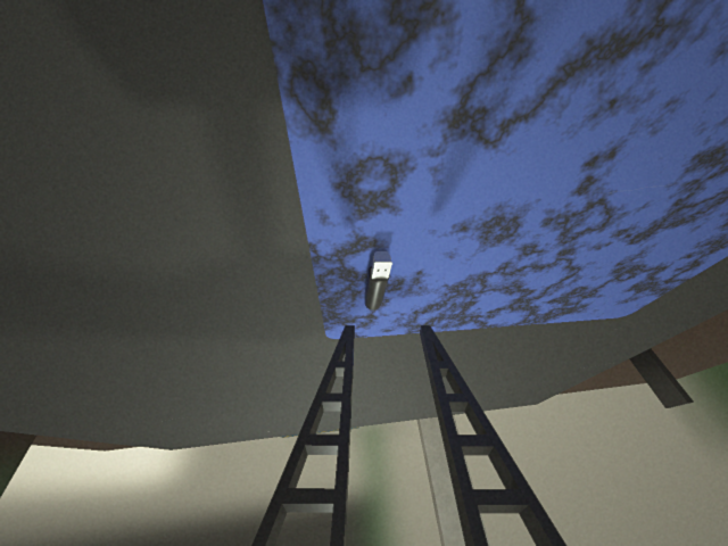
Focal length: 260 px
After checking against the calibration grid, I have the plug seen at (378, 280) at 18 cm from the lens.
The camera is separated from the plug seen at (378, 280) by 18 cm.
